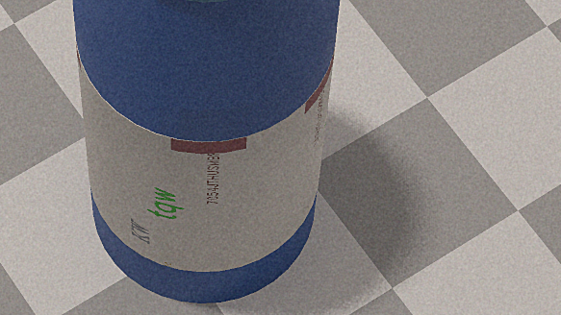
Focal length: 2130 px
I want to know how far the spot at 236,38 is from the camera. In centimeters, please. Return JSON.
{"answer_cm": 32.6}
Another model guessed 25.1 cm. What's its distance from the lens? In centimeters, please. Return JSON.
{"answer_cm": 32.6}
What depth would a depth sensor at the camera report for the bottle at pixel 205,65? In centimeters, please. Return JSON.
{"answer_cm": 32.9}
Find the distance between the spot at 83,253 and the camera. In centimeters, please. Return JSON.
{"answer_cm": 40.8}
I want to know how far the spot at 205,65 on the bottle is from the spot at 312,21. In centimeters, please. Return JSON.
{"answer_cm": 1.9}
